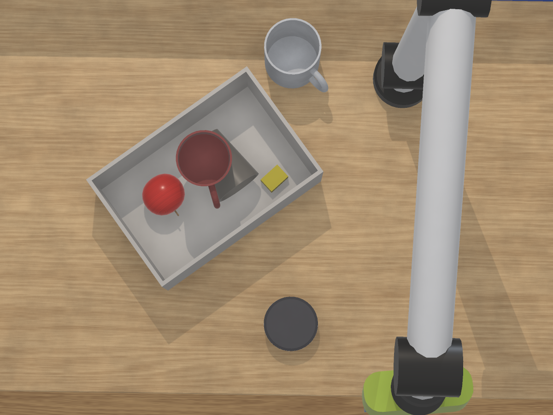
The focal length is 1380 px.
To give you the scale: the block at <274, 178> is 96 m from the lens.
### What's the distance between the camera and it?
It looks closer to 2.19 m, so I'd double-check that 96 m.

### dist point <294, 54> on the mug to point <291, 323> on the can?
0.44 m

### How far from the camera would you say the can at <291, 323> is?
2.16 m

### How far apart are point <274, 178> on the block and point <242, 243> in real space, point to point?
0.12 m

